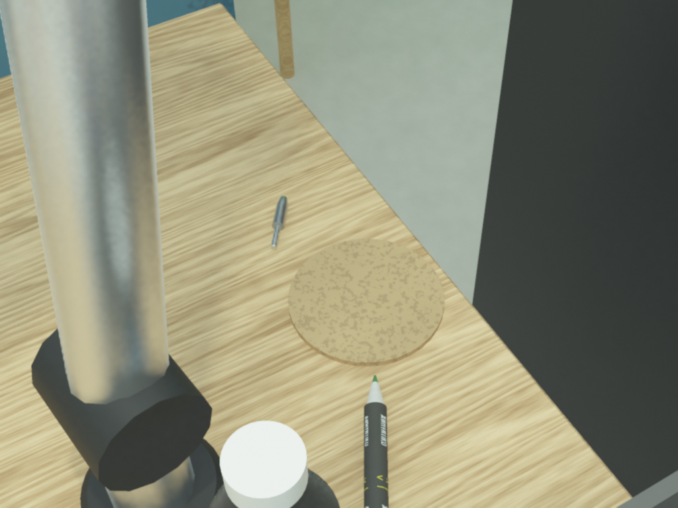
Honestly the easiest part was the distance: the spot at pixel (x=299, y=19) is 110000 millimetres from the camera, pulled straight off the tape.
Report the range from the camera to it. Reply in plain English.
About 2033 millimetres, going by the photo. Is 110000 millimetres a typo?
